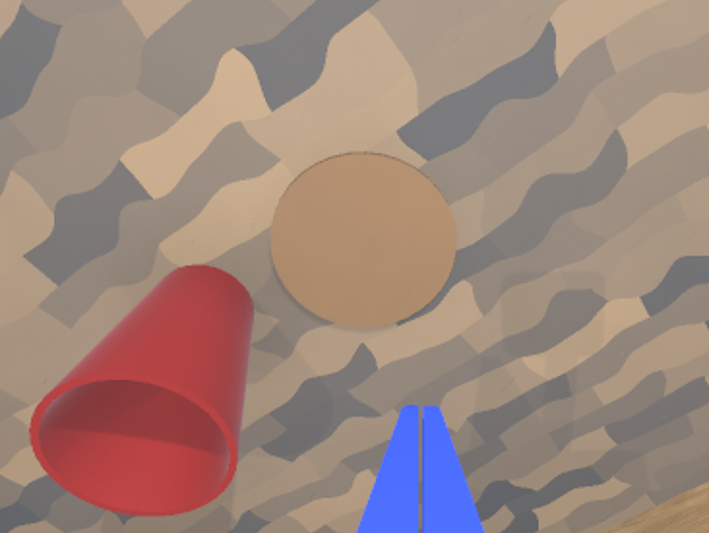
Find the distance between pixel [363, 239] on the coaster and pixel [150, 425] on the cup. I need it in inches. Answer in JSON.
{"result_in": 5.2}
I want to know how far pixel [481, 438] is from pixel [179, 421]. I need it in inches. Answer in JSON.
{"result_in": 7.4}
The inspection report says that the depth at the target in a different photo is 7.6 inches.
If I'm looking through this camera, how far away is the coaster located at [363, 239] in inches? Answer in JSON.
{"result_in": 11.2}
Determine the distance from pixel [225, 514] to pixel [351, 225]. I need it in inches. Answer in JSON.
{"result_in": 9.1}
